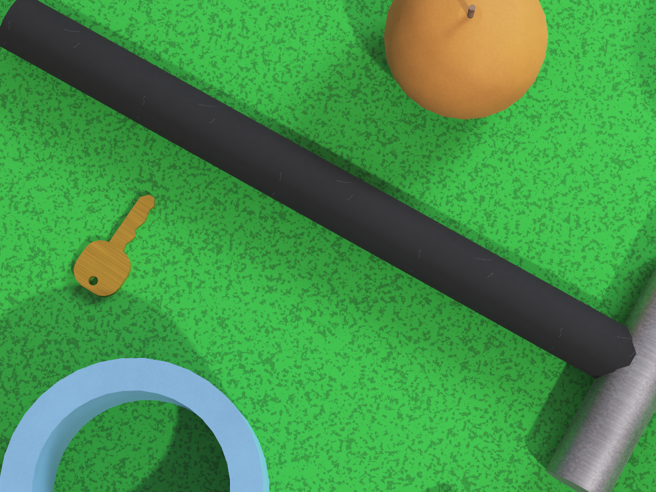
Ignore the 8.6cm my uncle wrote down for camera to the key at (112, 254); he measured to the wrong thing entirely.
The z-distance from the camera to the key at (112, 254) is 71.7cm.
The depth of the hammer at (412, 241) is 69.3cm.
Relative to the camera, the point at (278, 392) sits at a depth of 71cm.
